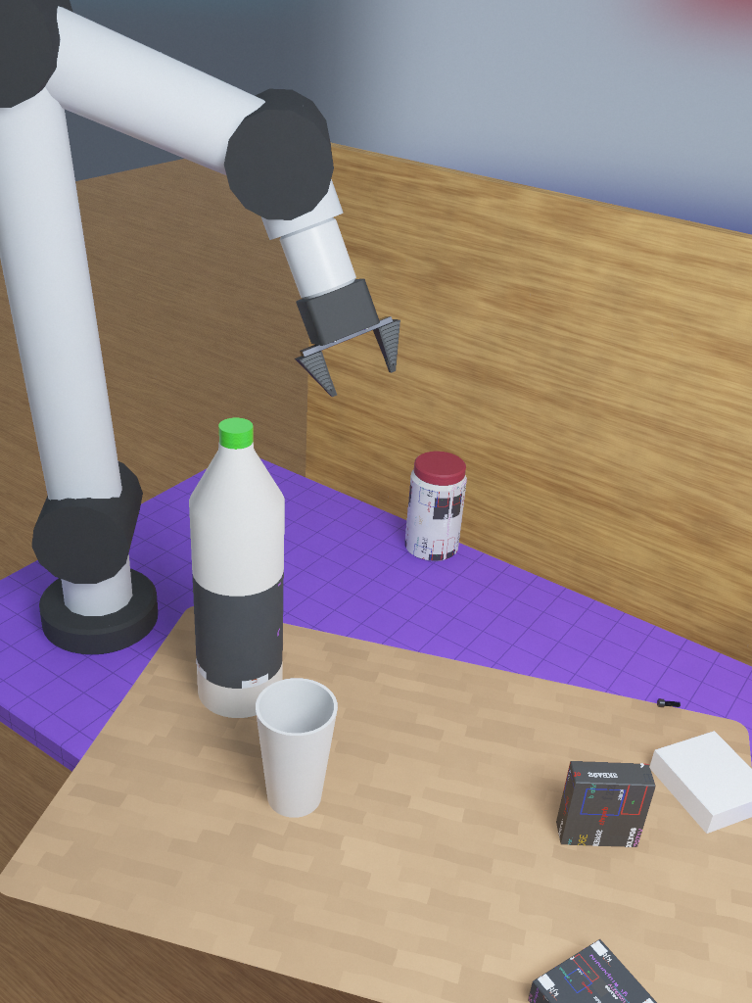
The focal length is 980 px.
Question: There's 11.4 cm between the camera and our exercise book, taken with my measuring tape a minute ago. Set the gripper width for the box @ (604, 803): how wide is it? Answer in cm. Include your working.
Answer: Distance ~ 86.8 cm
Endpoints: (560, 802), (649, 806)
Span in pixels = sqrt((649 - 560)**2 + (806 - 802)**2) = 89 px
Actual span = distance * span in pixels / focal length = 86.8 * 89 / 980 = 7.9 cm
